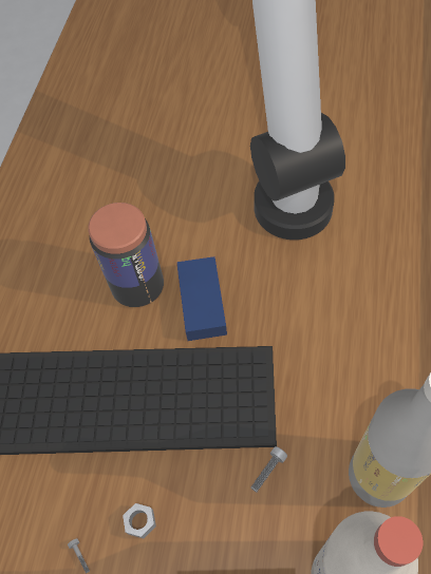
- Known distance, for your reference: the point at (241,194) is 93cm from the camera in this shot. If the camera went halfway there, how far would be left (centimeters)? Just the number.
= 46.5
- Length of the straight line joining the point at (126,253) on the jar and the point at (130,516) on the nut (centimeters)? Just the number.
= 30.1
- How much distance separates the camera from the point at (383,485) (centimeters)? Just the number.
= 60.6
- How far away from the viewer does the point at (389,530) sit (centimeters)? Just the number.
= 39.8
